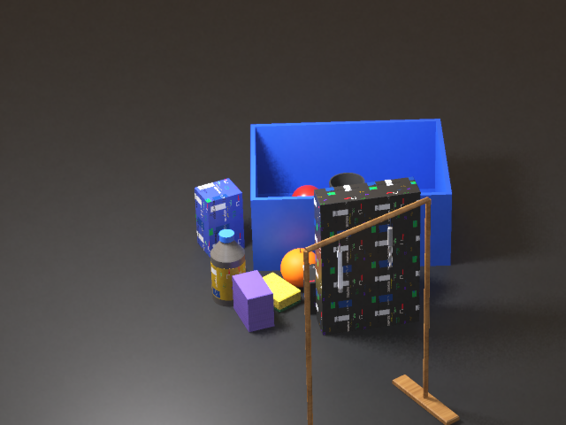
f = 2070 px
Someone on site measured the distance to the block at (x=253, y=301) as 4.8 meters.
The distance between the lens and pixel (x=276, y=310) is 4.9 meters.
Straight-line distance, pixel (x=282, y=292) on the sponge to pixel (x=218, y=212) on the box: 0.3 meters.
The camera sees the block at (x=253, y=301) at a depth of 4.8 meters.
